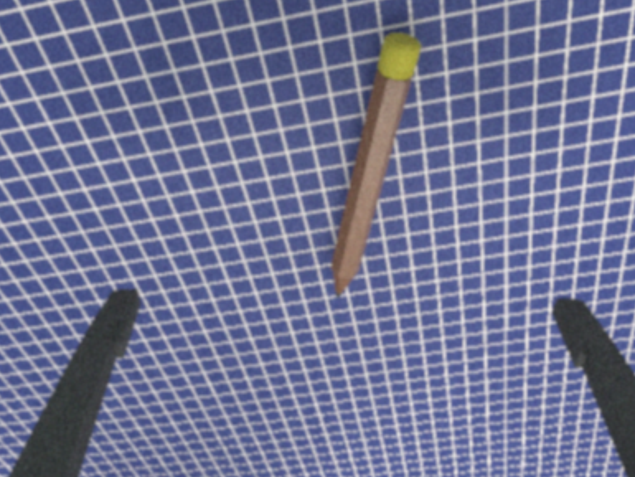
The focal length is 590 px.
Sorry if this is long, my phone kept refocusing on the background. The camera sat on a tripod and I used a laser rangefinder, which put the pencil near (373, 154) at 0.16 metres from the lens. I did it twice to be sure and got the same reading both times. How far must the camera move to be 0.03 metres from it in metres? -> 0.13
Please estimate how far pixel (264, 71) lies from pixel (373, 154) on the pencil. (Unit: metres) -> 0.04
